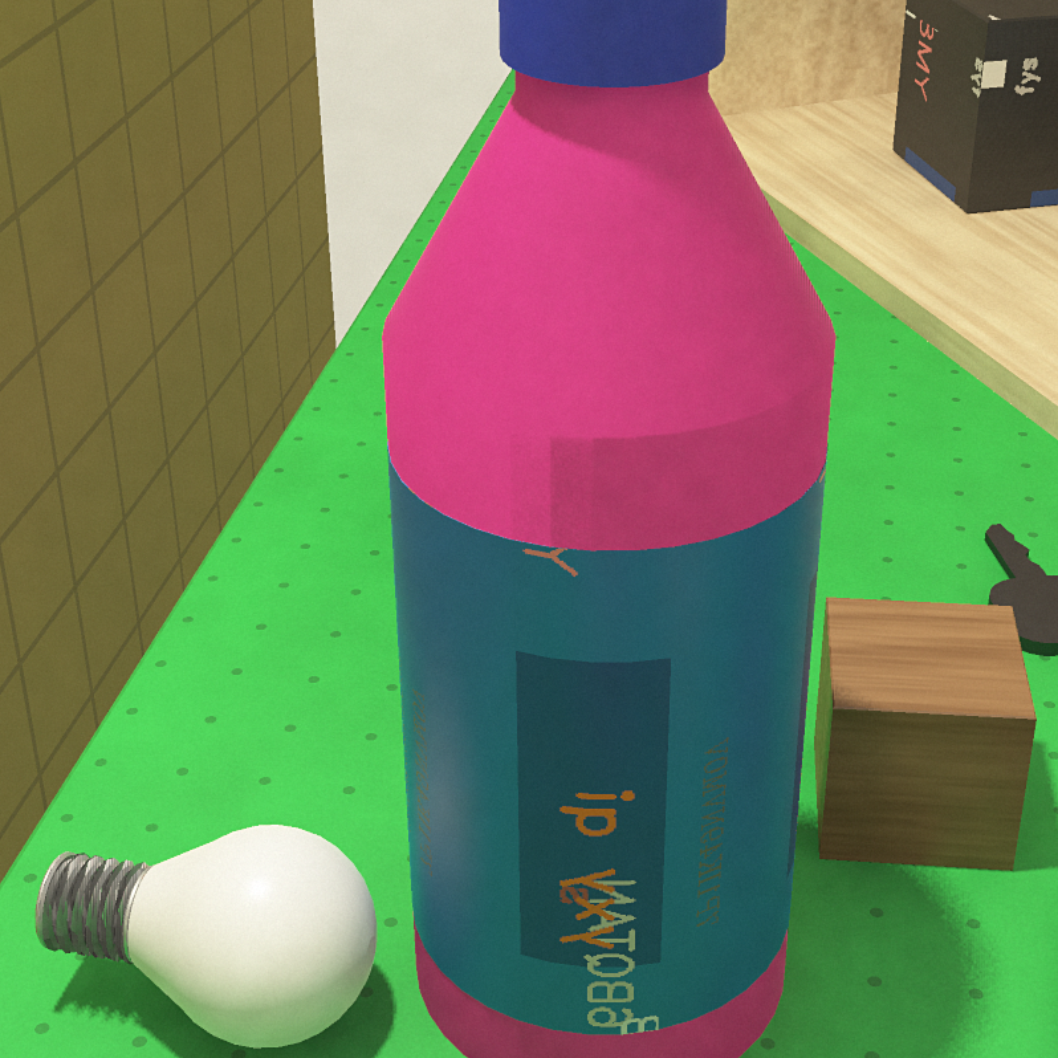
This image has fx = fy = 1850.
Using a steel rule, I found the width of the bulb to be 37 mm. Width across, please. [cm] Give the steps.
True span = 3.7 cm (as stated)
So the width is 3.7 cm.
